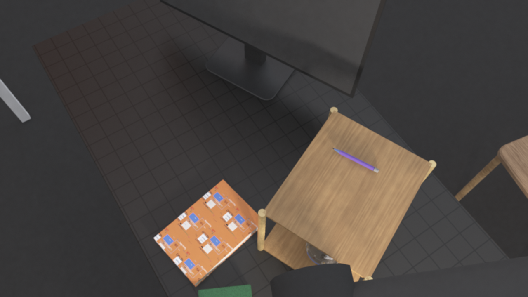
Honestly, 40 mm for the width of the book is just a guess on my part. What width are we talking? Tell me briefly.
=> Probably around 146 mm.
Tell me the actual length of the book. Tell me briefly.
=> 207 mm or so.
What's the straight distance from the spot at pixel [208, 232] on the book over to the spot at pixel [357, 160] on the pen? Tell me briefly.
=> approx 379 mm
